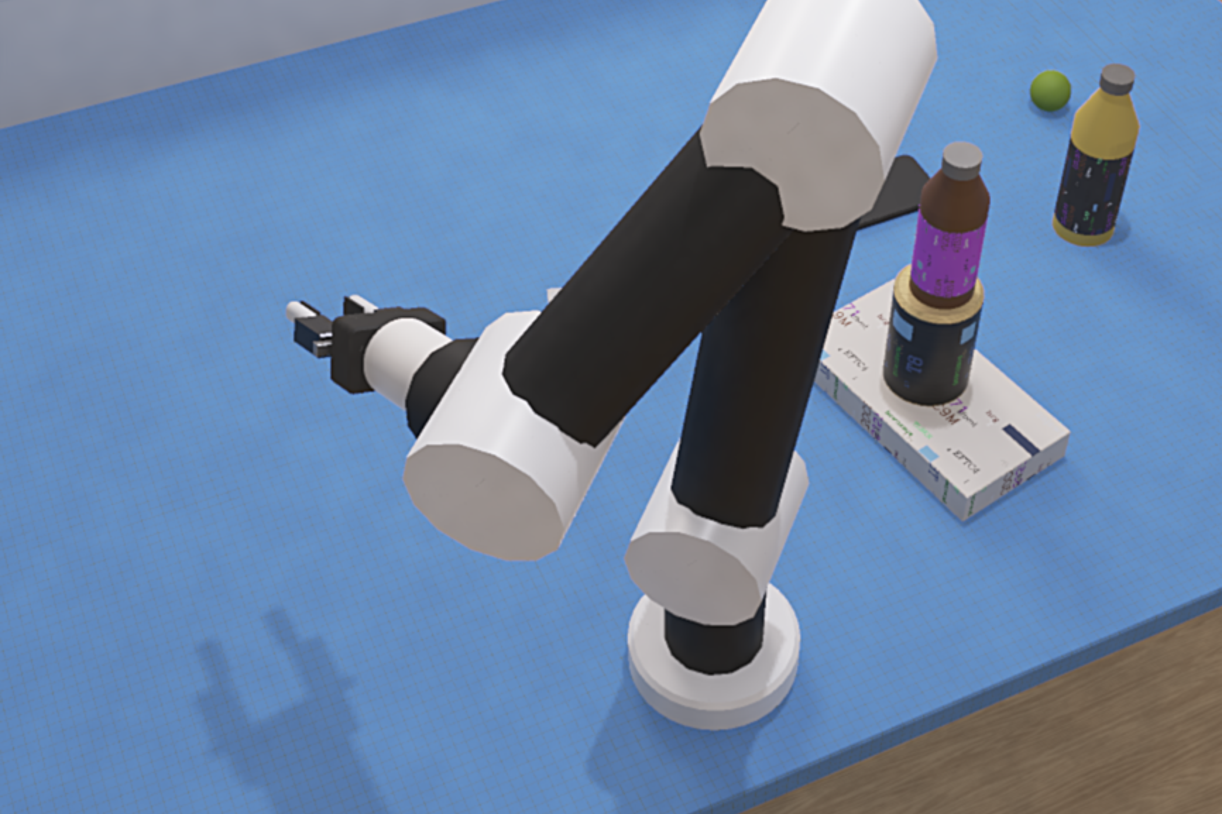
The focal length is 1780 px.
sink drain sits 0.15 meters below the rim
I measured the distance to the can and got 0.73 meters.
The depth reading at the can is 0.73 meters.
